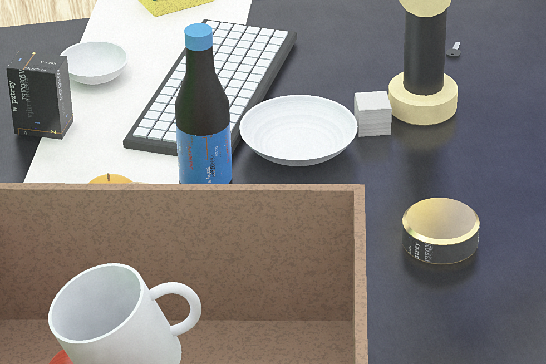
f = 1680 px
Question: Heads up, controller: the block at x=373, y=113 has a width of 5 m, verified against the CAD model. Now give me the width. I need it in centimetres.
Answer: I think there's been a mix-up: it looks like 5 centimetres, not 5 m.

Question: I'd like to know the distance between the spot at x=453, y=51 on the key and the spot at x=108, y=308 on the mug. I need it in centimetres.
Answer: 79 centimetres

